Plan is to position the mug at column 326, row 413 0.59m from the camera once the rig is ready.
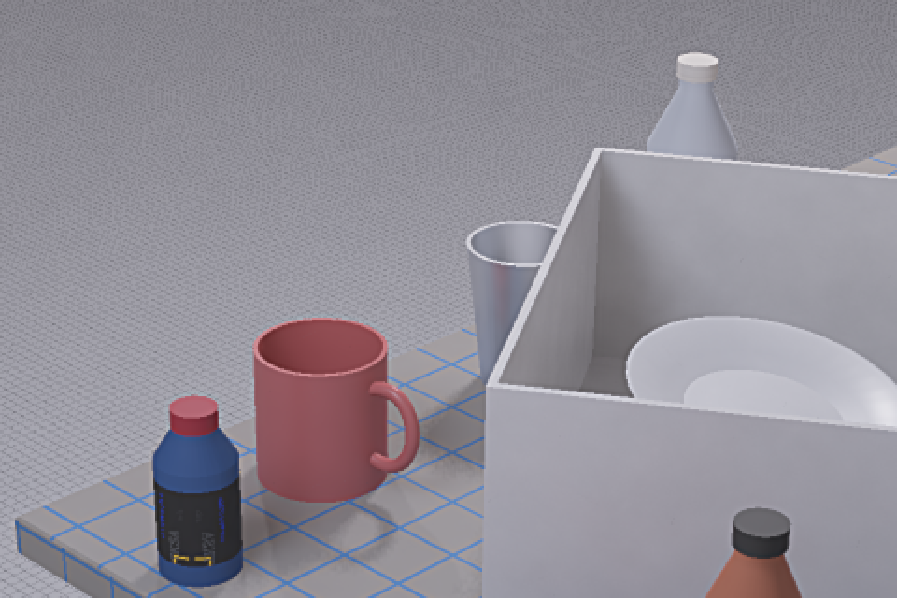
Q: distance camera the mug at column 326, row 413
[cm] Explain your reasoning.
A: True size ~ 10.9 cm
Edges: (254, 412), (411, 407)
Apparent size = sqrt((411 - 254)**2 + (412 - 407)**2) = 157 px
Focal length ~ 2300 px
Depth = focal length * true size / apparent size = 2300 * 10.9 / 157 = 159.7 cm
